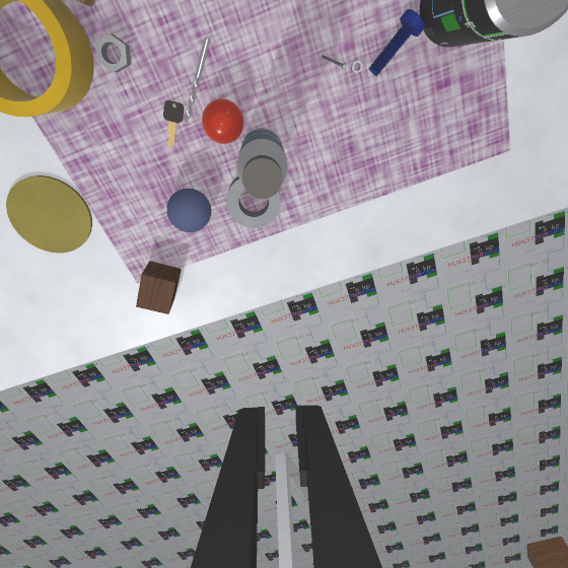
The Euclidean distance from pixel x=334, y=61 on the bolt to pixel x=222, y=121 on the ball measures 12 cm.
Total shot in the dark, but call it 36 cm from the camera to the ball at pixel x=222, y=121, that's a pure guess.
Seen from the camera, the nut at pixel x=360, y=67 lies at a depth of 36 cm.
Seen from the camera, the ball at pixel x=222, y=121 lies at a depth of 35 cm.
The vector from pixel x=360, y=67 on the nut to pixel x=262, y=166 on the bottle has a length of 17 cm.
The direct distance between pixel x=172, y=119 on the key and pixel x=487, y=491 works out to 275 cm.
